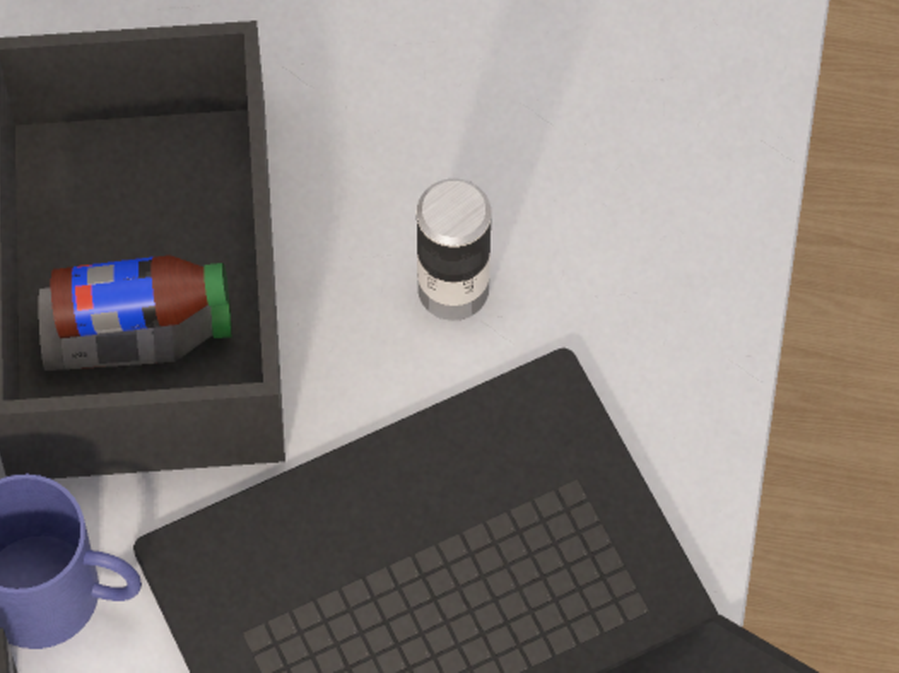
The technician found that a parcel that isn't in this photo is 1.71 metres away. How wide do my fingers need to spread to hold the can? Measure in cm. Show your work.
Depth: about 243.2 cm
Edge pixels: (417, 249), (489, 249)
Apparent size = 489 - 417 = 72 px
Focal length: about 3420 px
Real size = depth * apparent size / focal length = 243.2 * 72 / 3420 = 5.1 cm
